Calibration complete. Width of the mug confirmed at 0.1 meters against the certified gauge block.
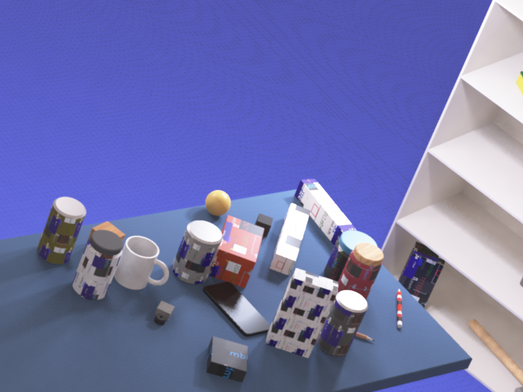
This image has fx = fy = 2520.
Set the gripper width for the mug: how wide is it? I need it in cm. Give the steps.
Physical size ≈ 10.0 cm (as stated)
Answer: 10.0 cm
